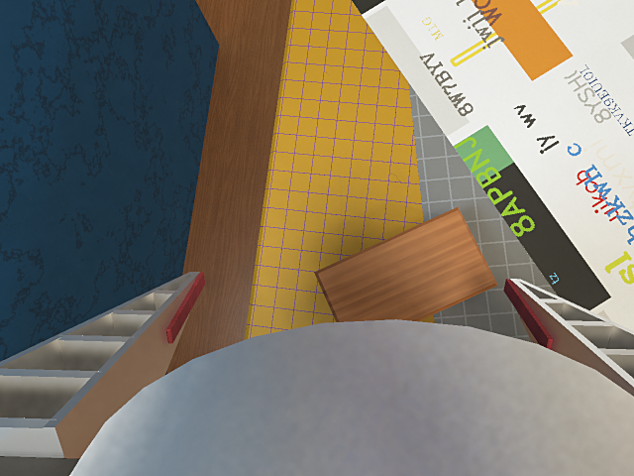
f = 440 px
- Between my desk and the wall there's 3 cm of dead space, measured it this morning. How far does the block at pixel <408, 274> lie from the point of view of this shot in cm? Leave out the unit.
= 17.1
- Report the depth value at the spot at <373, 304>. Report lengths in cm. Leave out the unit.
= 17.1
